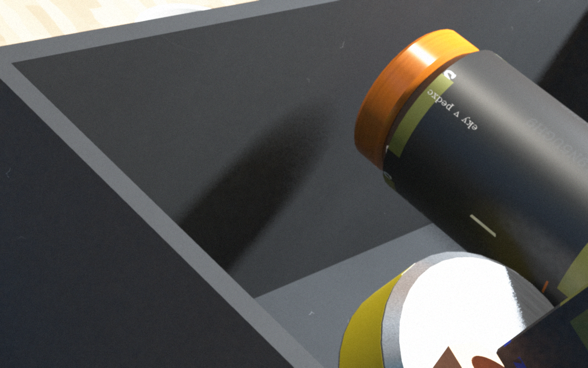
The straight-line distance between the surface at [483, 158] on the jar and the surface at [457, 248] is 23cm.
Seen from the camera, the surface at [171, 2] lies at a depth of 81cm.
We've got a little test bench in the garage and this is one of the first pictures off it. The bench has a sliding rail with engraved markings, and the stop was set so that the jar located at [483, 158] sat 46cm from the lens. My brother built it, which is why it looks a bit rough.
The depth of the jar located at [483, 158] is 46cm.
